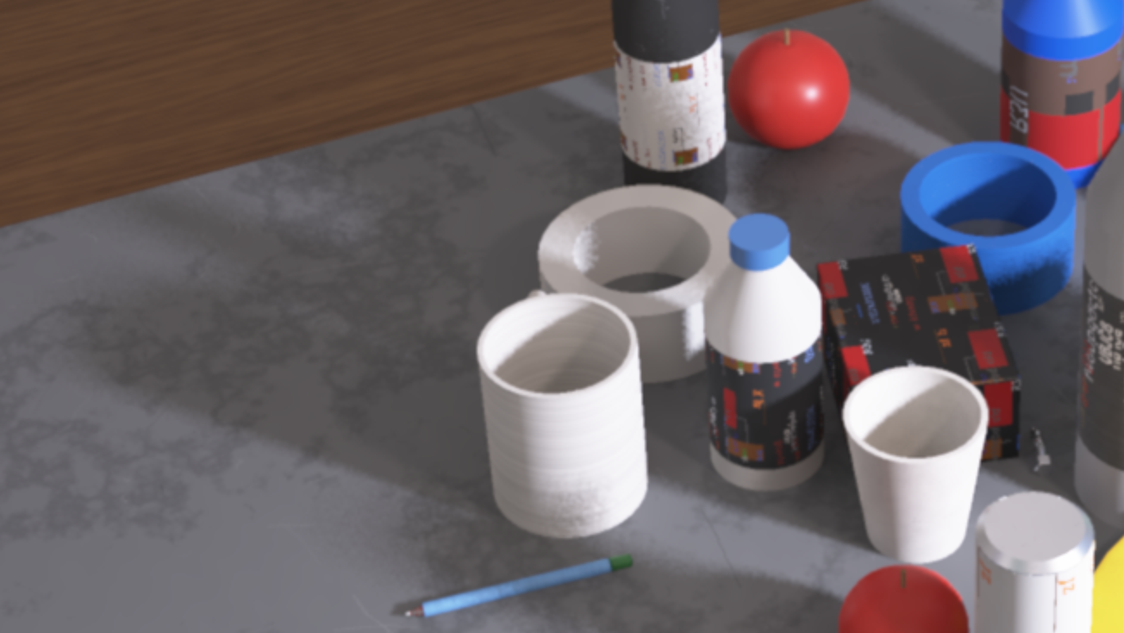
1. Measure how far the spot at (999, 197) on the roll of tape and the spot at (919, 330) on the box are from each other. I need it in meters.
0.17 metres.
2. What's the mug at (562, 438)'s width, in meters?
0.08 metres.
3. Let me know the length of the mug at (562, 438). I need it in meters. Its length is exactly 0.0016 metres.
0.0016 metres can't be right. It looks like about 0.13 metres.
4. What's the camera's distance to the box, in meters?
1.64 metres.
